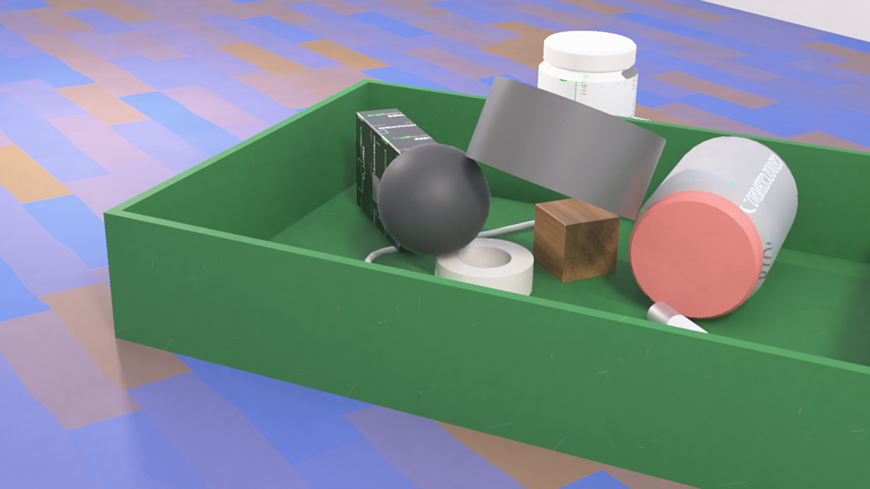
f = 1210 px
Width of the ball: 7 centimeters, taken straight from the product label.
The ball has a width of 7 centimeters.
